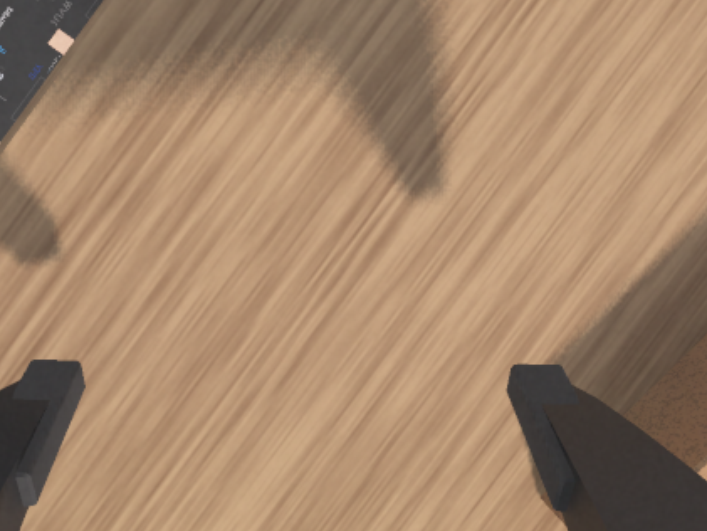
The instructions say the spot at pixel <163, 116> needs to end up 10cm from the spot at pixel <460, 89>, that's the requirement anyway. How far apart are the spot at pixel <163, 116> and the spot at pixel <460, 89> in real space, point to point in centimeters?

Just about 7cm.

